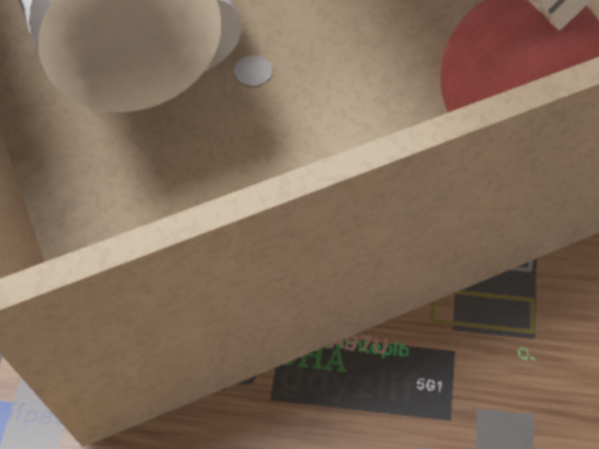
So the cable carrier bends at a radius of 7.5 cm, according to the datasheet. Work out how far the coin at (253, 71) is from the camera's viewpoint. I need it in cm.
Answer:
Approx. 43.9 cm.
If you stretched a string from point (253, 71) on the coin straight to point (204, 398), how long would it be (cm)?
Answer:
Approx. 16.6 cm.
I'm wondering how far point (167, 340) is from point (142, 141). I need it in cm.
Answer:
Approx. 14.3 cm.
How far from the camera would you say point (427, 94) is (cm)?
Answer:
Approx. 43 cm.
